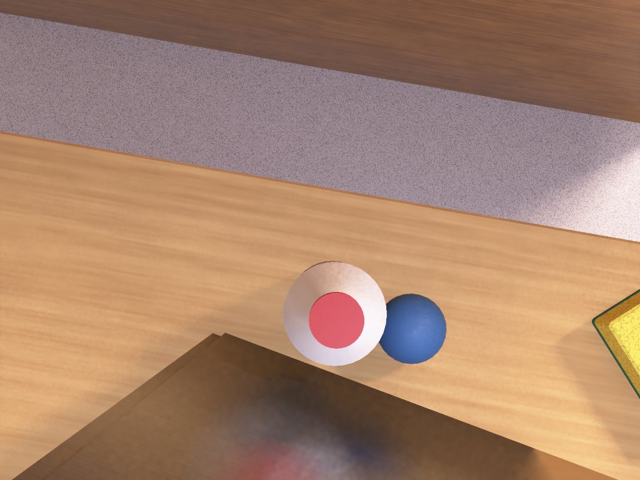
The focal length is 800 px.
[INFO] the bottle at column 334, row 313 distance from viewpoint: 0.43 meters.
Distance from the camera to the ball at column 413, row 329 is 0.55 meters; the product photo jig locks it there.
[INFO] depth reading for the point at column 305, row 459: 0.32 meters.
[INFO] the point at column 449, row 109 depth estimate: 1.39 meters.
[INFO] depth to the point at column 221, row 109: 1.39 meters.
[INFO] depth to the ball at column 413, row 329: 0.55 meters.
